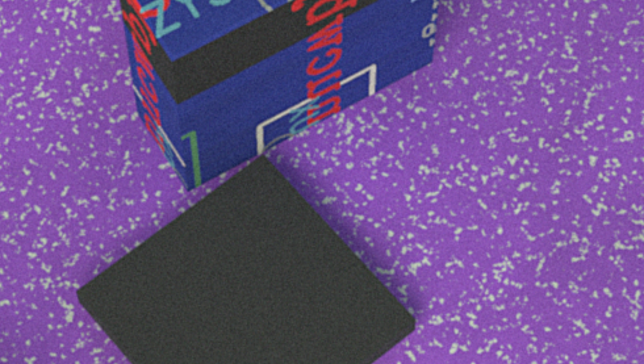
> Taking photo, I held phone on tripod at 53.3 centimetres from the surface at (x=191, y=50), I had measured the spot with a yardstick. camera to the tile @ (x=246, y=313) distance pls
Around 57.5 centimetres.
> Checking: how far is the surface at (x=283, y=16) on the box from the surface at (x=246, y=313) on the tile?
Around 8.3 centimetres.
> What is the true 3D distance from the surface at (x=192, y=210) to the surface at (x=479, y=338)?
Around 8.5 centimetres.
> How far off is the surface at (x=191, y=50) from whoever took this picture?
53.3 centimetres.
